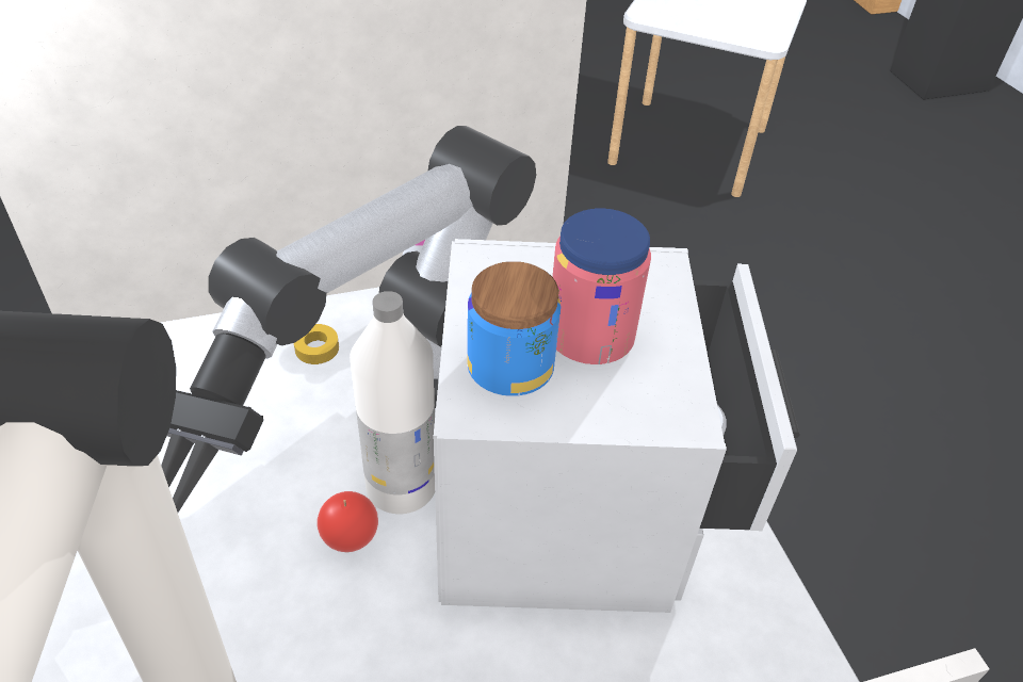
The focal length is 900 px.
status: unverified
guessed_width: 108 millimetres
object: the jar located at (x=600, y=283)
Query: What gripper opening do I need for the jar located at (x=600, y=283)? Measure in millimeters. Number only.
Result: 79
